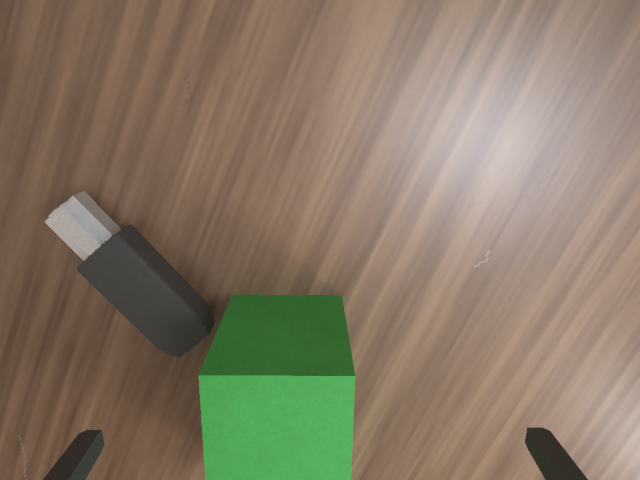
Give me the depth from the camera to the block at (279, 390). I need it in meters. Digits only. 0.102
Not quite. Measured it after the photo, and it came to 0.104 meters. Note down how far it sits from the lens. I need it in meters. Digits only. 0.104
